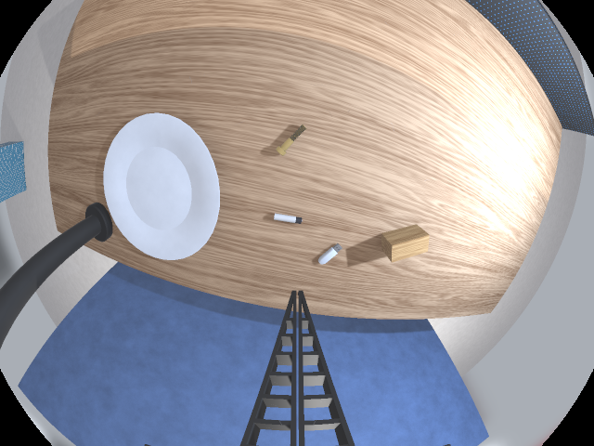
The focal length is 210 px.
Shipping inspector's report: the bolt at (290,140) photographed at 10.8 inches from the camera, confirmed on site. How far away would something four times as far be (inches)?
43.2 inches
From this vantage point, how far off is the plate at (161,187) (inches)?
11.8 inches
